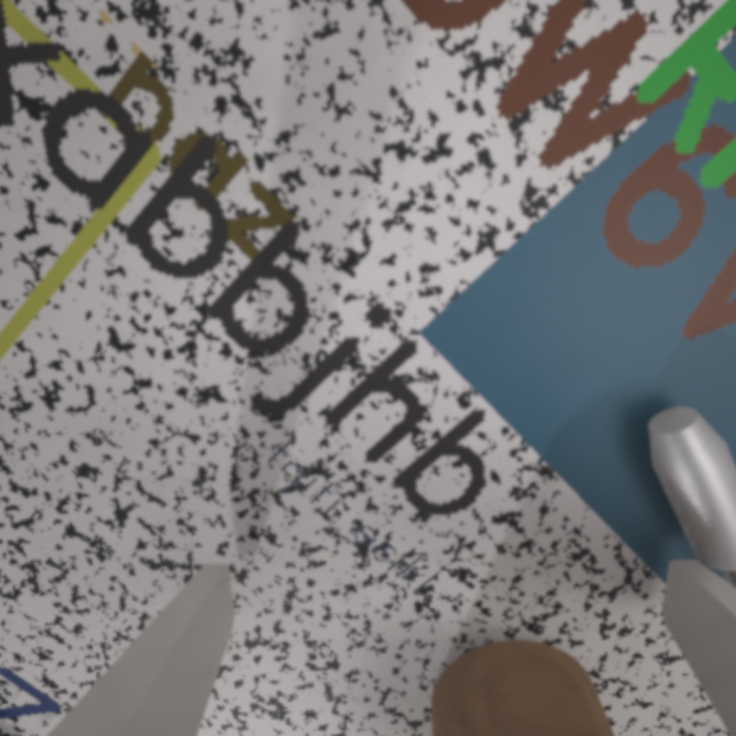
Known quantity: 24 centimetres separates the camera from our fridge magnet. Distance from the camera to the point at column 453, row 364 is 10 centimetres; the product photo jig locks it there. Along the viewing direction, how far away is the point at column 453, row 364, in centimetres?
10 centimetres
